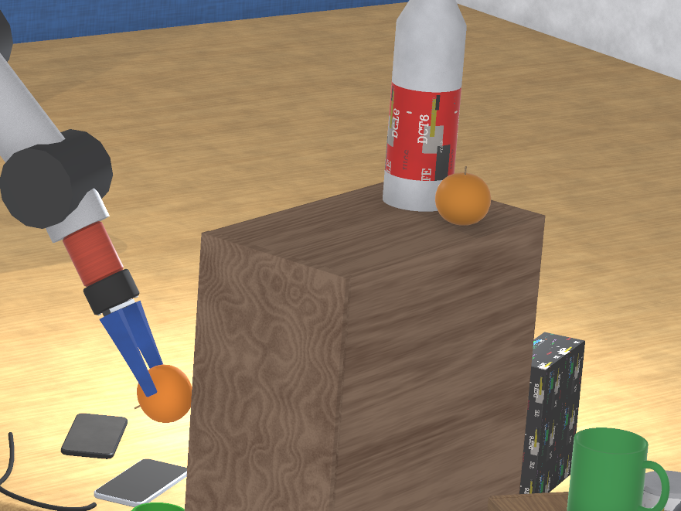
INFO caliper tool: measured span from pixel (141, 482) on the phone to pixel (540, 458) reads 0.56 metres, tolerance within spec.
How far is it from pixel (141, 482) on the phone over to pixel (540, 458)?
0.56 metres.

